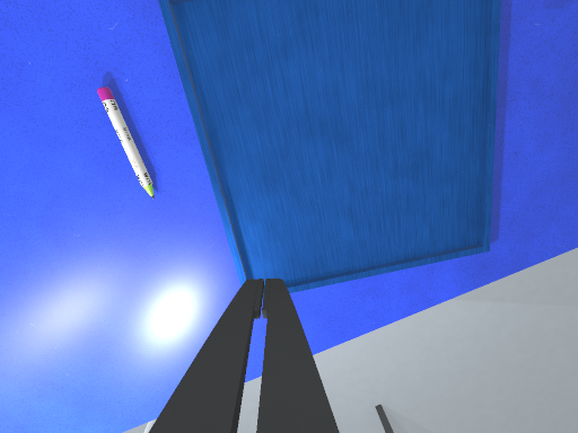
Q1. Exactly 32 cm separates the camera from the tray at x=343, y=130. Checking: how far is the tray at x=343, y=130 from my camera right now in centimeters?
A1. 32

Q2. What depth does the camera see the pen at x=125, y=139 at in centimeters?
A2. 29.7

